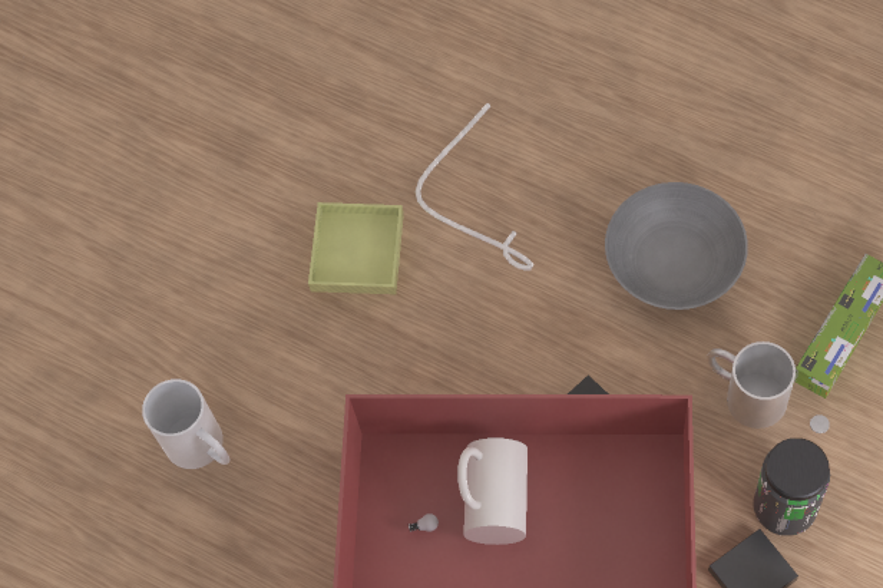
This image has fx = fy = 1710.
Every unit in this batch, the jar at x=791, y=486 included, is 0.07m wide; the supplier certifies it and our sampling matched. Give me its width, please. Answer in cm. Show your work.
Physical span = 7.0 cm (as stated)
Answer: 7.0 cm
